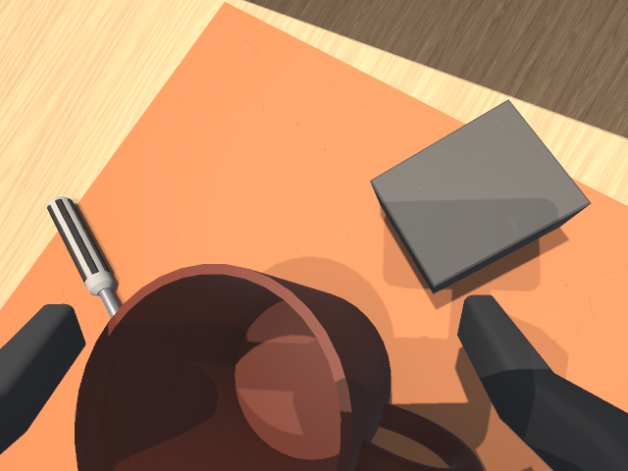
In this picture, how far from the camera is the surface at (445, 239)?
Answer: 16.2 cm.
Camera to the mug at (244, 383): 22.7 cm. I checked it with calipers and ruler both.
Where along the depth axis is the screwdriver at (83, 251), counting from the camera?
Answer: 26.3 cm.
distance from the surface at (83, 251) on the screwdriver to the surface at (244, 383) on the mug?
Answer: 13.7 cm.
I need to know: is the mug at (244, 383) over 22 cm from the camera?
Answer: Yes.
